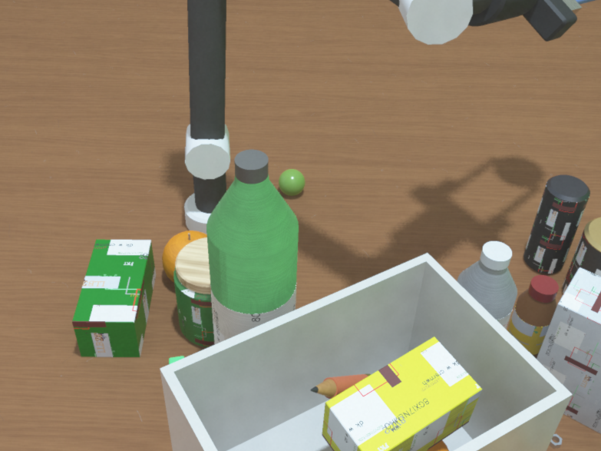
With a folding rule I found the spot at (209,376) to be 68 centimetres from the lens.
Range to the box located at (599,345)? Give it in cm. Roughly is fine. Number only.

74

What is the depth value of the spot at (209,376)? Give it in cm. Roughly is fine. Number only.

68

